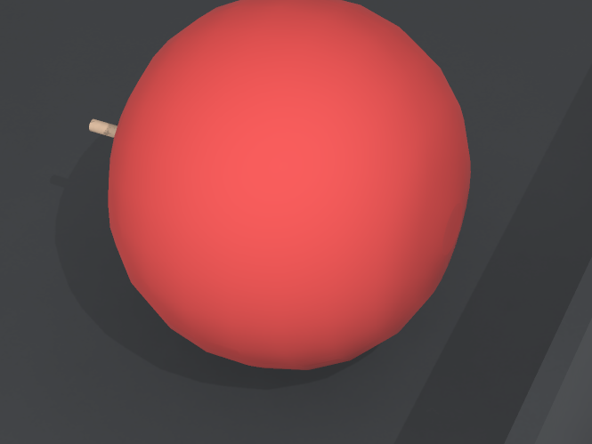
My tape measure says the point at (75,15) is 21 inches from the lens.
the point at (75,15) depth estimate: 21 inches.
